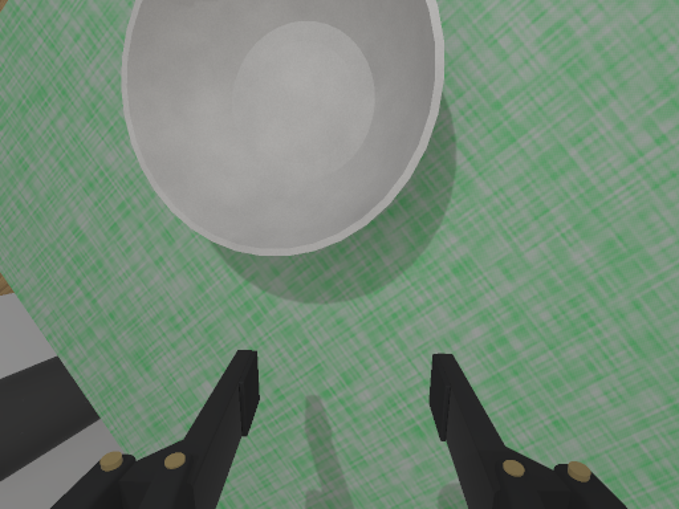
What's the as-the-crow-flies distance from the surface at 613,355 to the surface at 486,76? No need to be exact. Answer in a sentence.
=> The distance is about 13 cm.
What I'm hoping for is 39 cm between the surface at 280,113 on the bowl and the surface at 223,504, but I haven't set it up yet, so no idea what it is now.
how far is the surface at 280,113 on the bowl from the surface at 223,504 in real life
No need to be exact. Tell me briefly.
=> 23 cm
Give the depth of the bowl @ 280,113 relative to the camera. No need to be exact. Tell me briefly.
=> Around 19 cm.
